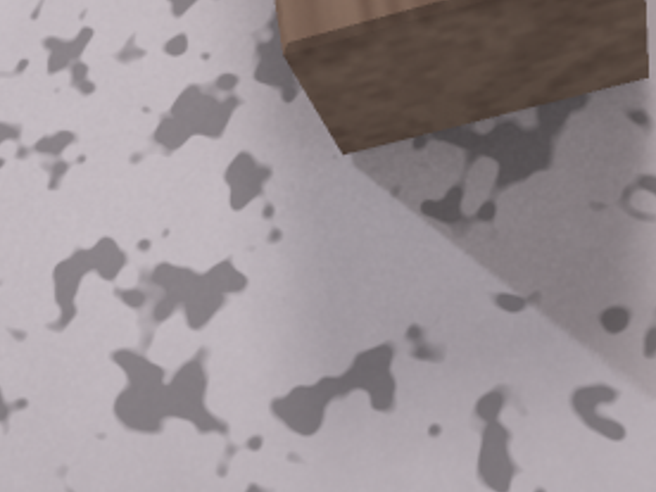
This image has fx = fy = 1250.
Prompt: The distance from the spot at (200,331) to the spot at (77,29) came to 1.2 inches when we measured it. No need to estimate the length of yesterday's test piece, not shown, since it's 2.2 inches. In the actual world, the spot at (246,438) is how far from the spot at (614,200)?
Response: 1.2 inches

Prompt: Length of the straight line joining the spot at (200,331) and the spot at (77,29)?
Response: 1.2 inches

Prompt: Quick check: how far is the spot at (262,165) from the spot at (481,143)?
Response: 0.7 inches

